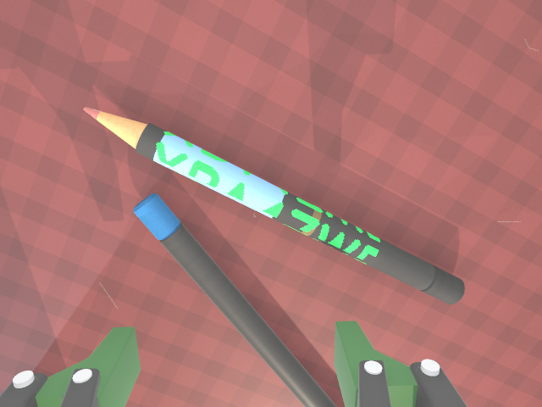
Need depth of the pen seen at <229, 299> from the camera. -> 13.3 cm
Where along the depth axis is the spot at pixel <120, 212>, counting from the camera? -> 13.2 cm
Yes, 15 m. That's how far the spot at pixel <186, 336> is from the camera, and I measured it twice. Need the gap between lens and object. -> That 15 m doesn't fit this picture. I'd estimate 14.8 cm.
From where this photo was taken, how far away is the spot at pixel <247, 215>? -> 13.4 cm
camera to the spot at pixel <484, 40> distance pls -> 11.9 cm
